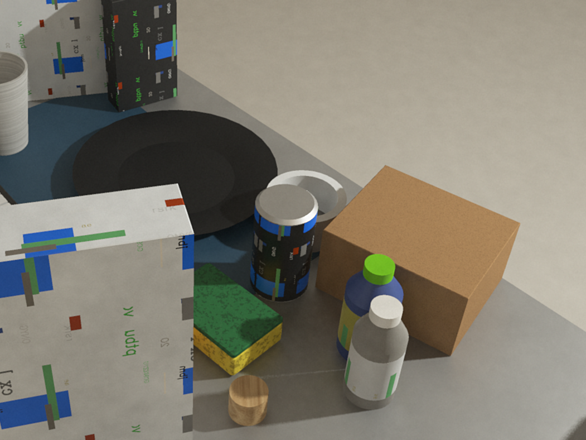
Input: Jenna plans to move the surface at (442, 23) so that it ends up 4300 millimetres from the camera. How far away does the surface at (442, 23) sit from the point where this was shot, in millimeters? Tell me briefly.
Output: Depth: 3157 millimetres.
